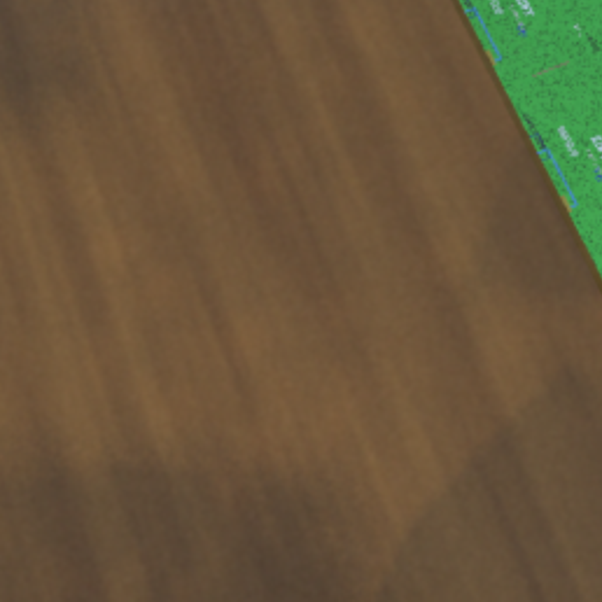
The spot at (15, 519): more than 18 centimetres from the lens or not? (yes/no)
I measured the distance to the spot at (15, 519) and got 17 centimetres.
no
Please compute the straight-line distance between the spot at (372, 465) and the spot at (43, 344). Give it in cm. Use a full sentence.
The direct distance between the spot at (372, 465) and the spot at (43, 344) works out to 6 centimetres.
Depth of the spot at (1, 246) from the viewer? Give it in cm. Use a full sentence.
The z-distance from the camera to the spot at (1, 246) is 19 centimetres.
